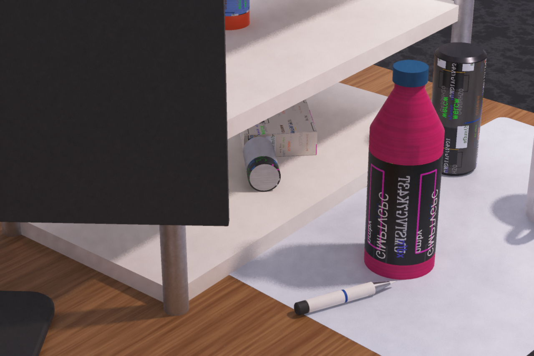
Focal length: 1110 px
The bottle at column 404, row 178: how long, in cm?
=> 19.8 centimetres
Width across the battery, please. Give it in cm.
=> 3.2 centimetres
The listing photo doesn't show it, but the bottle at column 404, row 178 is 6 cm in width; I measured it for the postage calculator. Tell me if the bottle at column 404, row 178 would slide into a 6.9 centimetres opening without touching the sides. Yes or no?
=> yes
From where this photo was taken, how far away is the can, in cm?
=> 106.7 centimetres
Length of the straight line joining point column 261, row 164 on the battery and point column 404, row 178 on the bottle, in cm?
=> 18 centimetres
